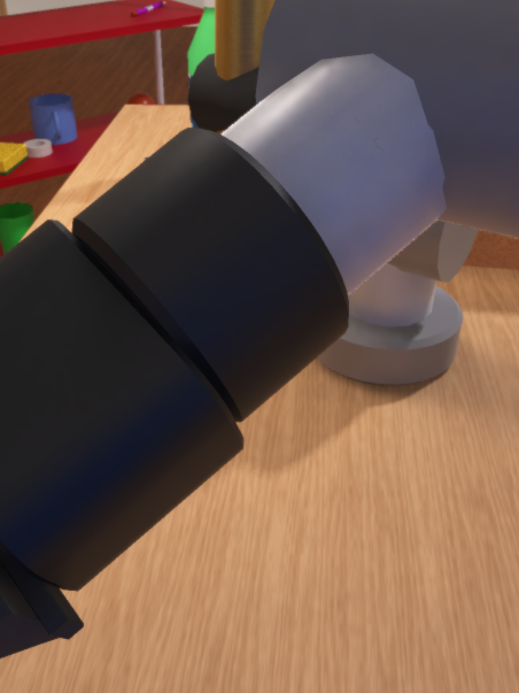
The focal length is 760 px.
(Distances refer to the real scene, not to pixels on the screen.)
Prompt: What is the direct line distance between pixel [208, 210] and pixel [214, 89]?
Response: Approximately 353 mm

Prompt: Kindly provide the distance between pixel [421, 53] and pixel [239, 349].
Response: Approximately 89 mm

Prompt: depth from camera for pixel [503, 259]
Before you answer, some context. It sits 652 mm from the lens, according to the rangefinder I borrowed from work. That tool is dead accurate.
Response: 652 mm

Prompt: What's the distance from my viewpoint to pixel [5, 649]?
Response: Approximately 194 mm

